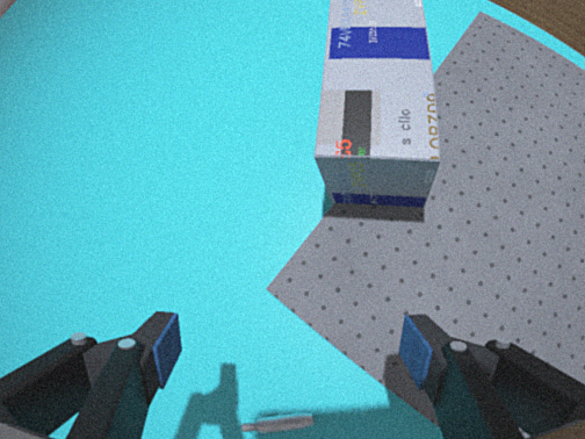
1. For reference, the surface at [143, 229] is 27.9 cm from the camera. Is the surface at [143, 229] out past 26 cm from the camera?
Yes
